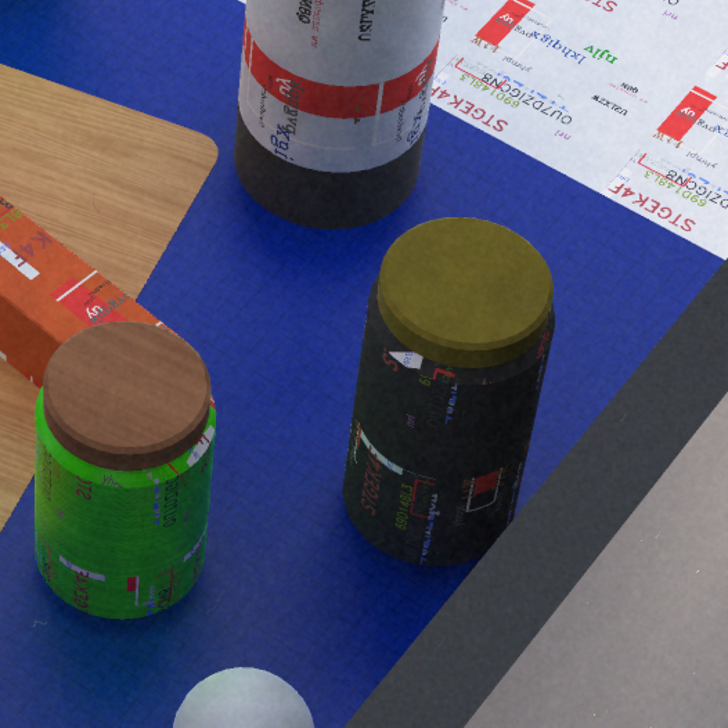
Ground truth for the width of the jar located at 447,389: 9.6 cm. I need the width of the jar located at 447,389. 9.6 cm
